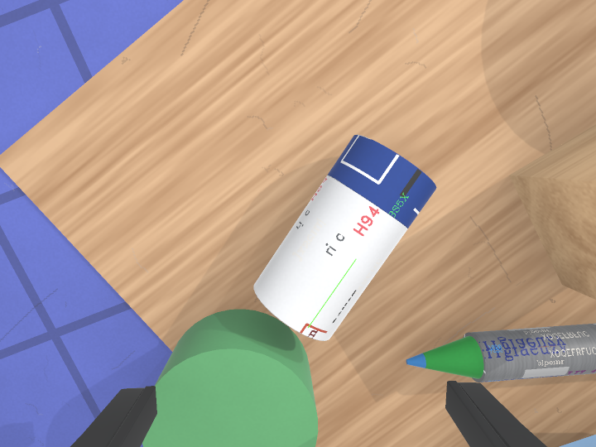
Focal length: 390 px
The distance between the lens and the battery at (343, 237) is 93 millimetres.
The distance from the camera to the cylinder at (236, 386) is 98 millimetres.
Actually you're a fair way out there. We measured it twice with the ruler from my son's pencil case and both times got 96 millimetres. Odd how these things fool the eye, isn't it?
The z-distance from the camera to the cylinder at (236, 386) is 96 millimetres.
